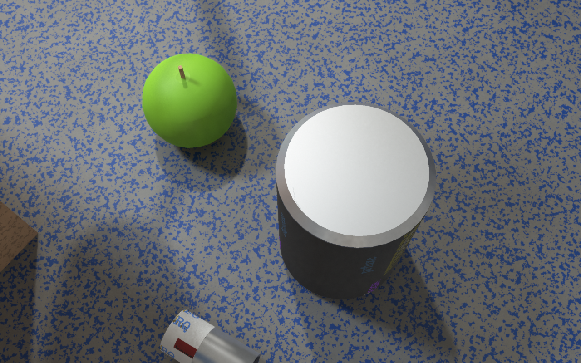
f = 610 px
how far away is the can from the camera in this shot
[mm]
About 270mm
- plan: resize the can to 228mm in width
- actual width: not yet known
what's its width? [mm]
About 71mm
